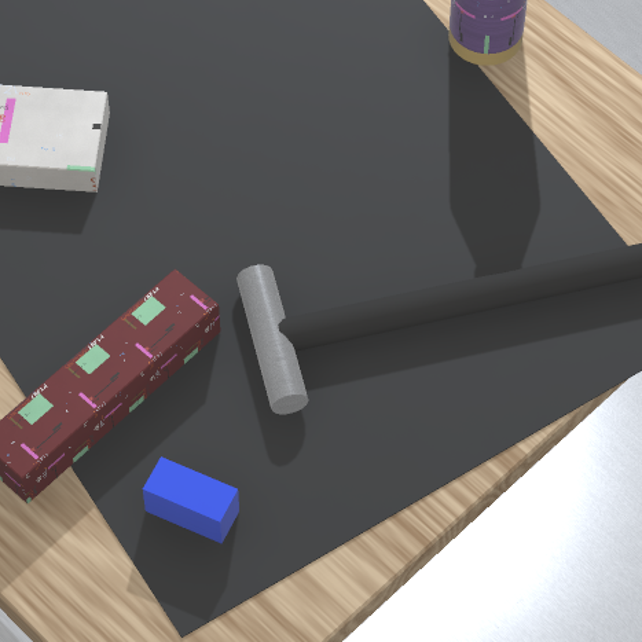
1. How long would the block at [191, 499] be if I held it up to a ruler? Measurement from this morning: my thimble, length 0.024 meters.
Roughly 0.06 meters
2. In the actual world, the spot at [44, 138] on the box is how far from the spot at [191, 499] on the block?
Roughly 0.32 meters
